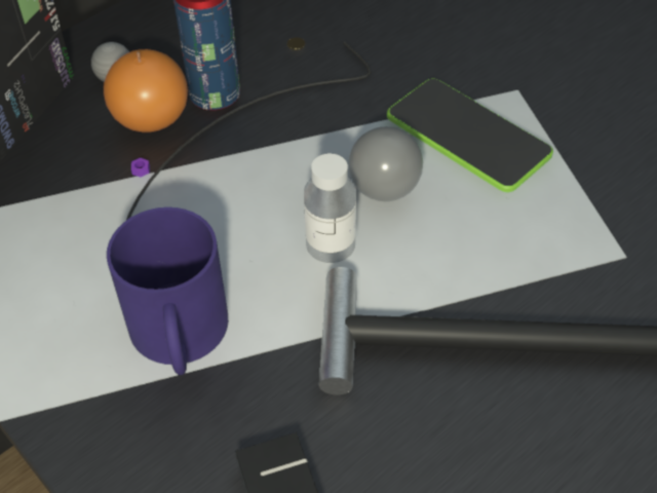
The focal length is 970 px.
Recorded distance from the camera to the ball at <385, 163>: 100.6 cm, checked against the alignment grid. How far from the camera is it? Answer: 100.6 cm
